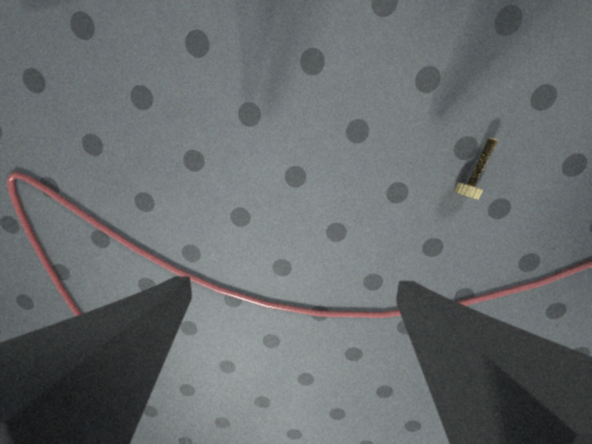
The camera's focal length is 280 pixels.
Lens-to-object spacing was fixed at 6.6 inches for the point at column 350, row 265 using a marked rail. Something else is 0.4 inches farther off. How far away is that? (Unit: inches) 7 inches
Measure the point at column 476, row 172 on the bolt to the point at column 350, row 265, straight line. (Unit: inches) About 3.2 inches
